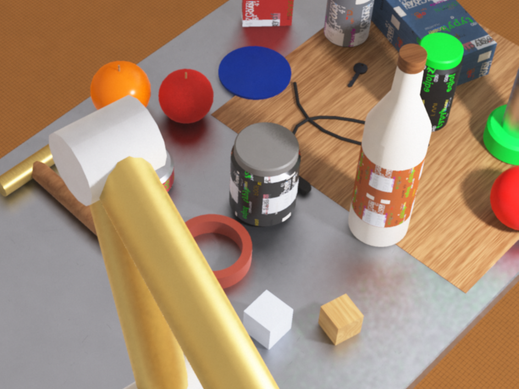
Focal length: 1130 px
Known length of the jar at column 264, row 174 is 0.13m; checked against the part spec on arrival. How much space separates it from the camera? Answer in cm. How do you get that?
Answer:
Actual size = 13.0 cm (given)
Endpoints: (260, 226), (268, 122)
Size in the image = √((268 - 260)² + (226 - 122)²) = 104 px
Depth = focal length · actual size / size in the image = 1130 · 13.0 / 104 = 141.2 cm
